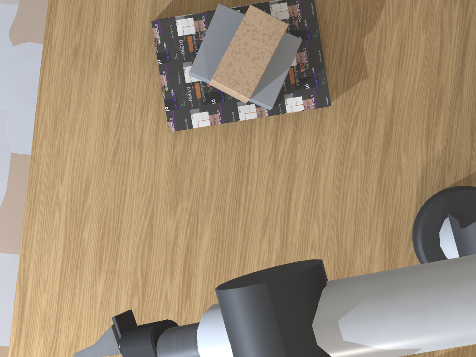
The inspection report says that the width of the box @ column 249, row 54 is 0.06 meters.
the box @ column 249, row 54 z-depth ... 1.59 meters
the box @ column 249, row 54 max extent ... 0.12 meters
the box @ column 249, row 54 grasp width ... 0.06 meters
